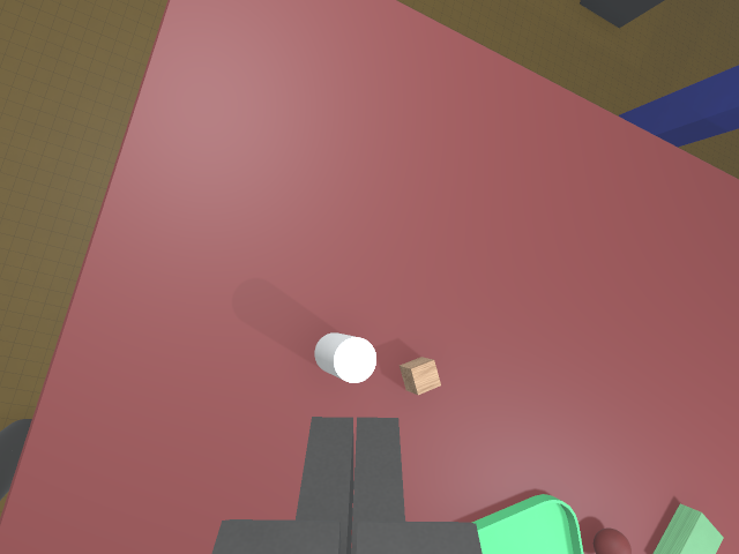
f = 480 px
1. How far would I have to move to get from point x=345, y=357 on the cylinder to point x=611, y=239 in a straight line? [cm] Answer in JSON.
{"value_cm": 39.8}
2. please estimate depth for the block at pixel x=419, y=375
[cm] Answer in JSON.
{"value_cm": 47.2}
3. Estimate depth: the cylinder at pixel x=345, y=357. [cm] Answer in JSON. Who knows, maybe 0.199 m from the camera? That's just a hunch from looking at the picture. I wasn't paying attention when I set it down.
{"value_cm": 40.9}
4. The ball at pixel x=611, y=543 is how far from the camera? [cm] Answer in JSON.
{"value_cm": 54.8}
